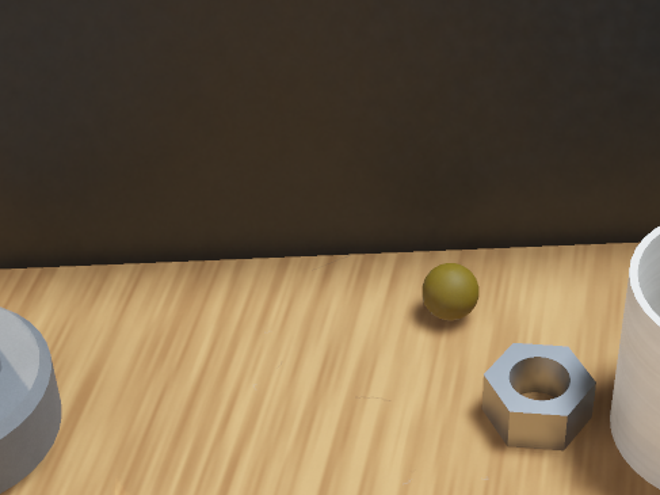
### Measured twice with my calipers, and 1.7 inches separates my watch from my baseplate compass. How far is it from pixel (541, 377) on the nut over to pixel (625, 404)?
The straight-line distance between pixel (541, 377) on the nut and pixel (625, 404) is 1.8 inches.

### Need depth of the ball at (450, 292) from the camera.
The camera depth at the ball at (450, 292) is 24.1 inches.

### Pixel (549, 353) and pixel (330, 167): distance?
A string stretched from pixel (549, 353) to pixel (330, 167) would measure 5 inches.

